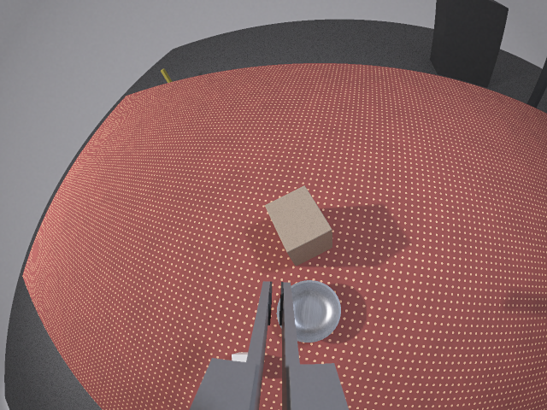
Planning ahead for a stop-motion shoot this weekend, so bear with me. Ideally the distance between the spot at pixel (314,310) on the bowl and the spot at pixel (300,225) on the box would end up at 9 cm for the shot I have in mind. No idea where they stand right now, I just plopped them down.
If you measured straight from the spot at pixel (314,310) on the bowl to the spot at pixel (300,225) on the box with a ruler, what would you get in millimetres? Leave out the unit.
123

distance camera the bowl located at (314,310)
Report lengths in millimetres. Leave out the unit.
289

